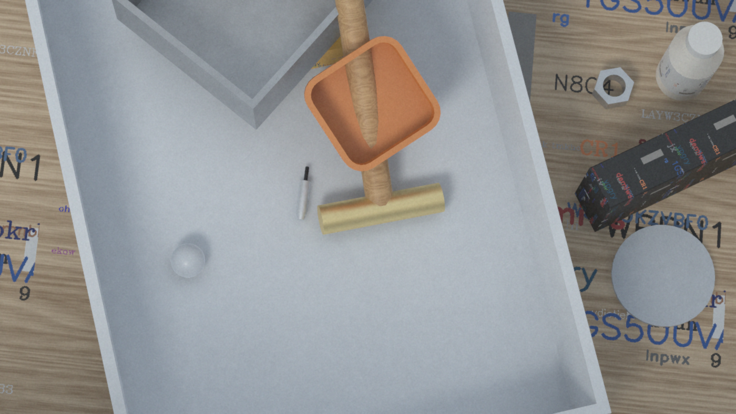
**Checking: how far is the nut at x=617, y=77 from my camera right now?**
Roughly 2.12 m from the viewpoint.

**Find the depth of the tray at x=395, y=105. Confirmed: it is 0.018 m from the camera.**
0.018 m can't be right. It looks like about 2.04 m.

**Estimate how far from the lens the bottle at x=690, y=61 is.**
2.04 m or so.

